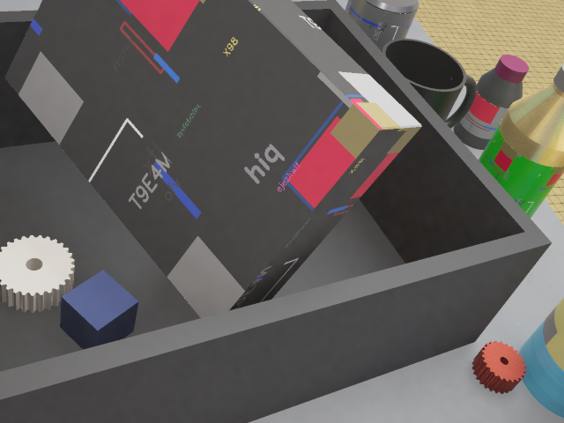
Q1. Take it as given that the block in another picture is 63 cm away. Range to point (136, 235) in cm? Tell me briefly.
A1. Depth: 42.6 cm.

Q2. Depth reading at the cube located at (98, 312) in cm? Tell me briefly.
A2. 44.4 cm, roughly.

